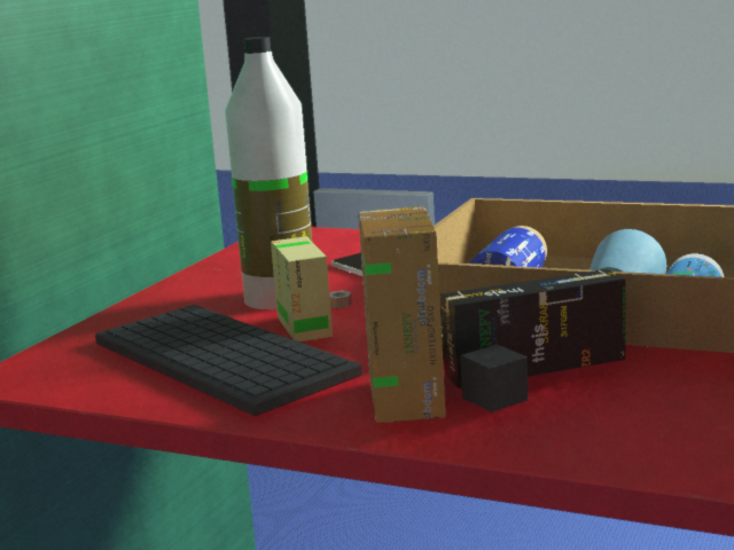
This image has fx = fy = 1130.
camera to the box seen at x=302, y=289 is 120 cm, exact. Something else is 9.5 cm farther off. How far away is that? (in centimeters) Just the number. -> 129.5
